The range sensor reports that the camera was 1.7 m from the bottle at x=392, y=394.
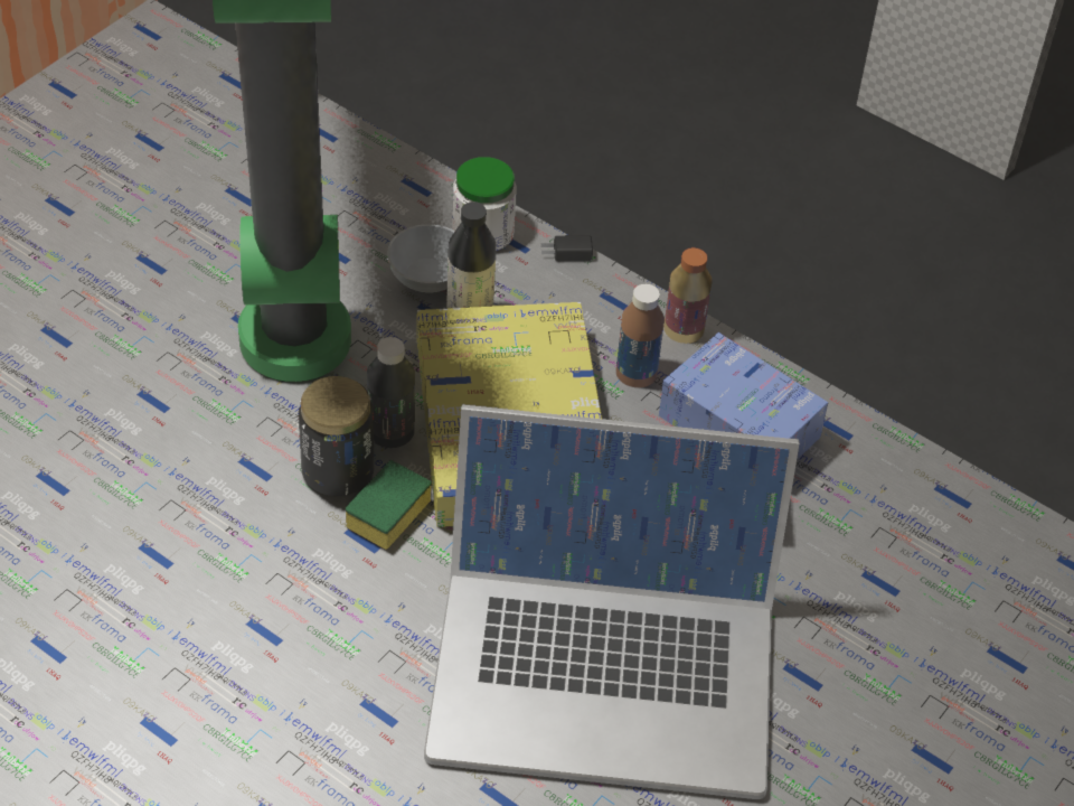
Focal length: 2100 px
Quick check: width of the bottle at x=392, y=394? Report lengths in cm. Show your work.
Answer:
Depth = 170.0 cm, as given
Opposite edges: (368, 392), (414, 392)
Apparent span = 414 − 368 = 46 px
Actual span = depth × apparent span / focal length = 170.0 × 46 / 2100 = 3.7 cm
